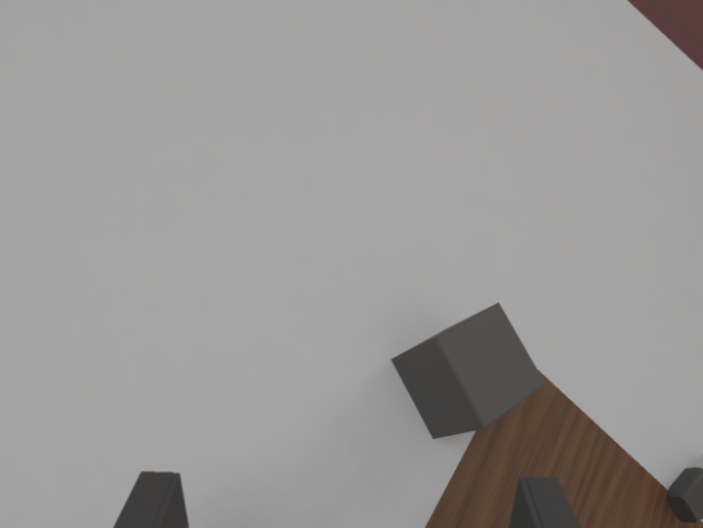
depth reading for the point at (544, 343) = 25.3 centimeters.
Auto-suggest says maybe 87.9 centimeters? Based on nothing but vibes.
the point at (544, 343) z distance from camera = 25.3 centimeters.
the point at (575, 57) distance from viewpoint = 35.4 centimeters.
